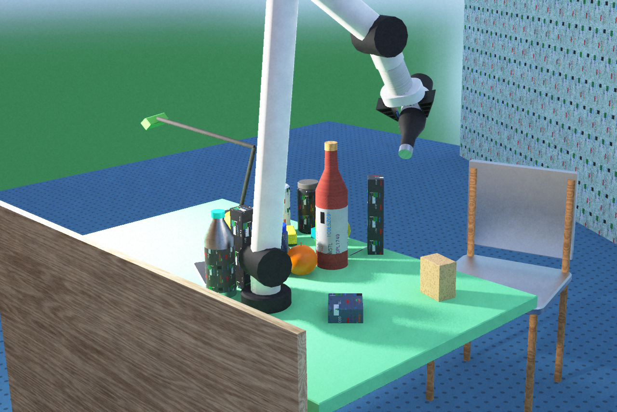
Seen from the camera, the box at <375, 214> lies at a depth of 2.23 metres.
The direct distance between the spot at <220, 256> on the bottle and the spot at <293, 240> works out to 0.38 metres.
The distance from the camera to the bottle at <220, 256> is 1.98 metres.
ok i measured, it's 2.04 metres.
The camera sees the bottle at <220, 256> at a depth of 2.04 metres.
